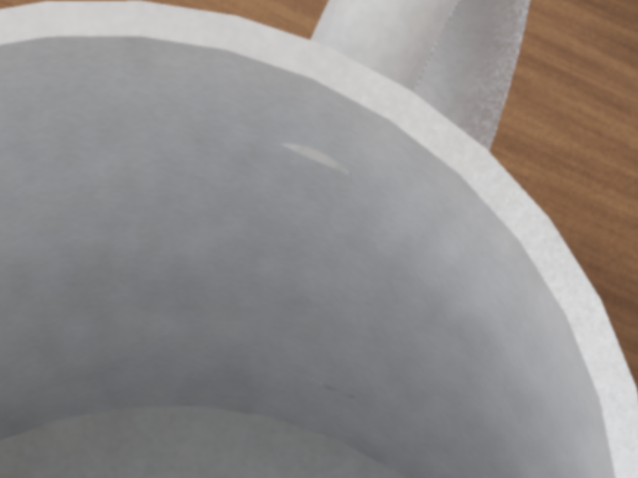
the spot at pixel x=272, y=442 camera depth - 19 inches
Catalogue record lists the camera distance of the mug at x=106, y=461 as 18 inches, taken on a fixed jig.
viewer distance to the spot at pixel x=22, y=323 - 16.8 inches
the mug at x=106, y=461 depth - 18 inches
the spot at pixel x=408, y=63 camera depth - 14.8 inches
